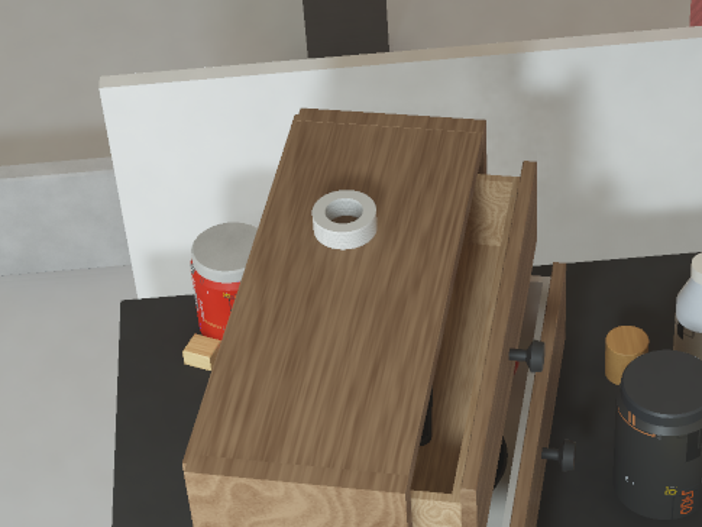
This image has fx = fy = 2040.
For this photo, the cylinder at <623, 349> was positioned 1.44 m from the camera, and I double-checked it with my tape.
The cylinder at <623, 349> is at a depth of 1.44 m.
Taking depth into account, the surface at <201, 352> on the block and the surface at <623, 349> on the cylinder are 0.31 m apart.
